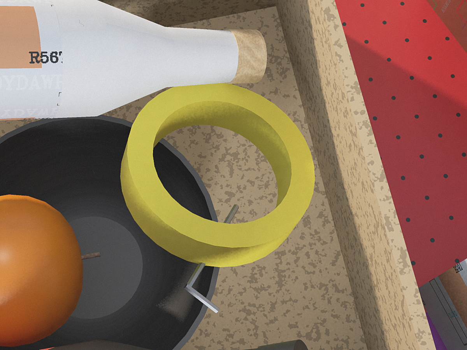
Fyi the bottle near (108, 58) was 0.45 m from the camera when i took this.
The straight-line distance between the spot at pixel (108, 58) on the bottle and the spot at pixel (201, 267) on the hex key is 0.14 m.
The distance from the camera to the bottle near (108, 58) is 0.45 m.
